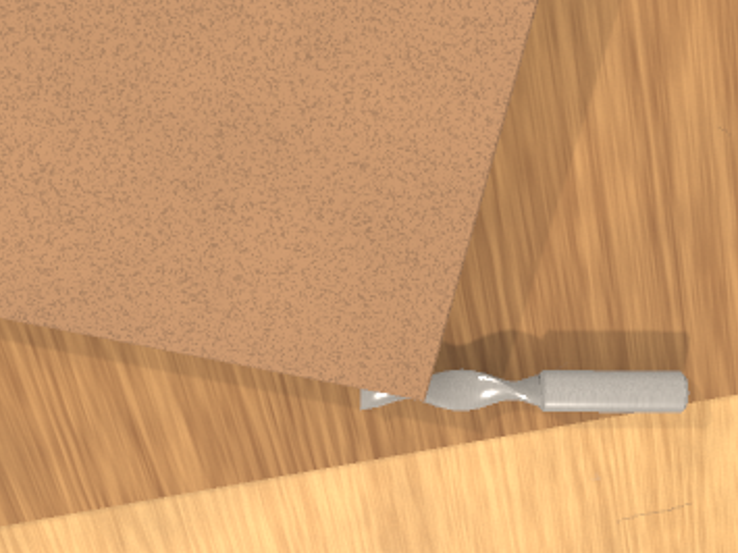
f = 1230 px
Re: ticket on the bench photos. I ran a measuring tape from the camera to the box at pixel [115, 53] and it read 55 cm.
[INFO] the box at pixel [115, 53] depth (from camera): 55 cm.
